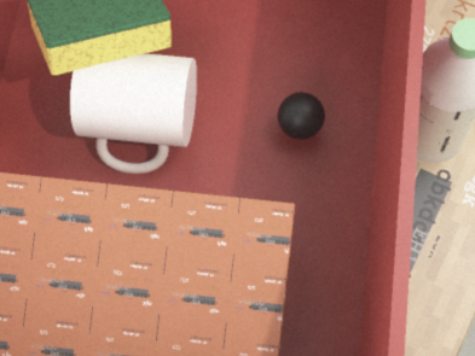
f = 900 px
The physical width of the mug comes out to 4.4 inches.
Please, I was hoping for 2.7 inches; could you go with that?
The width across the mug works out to 4.4 inches.
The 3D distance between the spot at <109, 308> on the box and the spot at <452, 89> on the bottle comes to 13.3 inches.
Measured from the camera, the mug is 31.1 inches away.
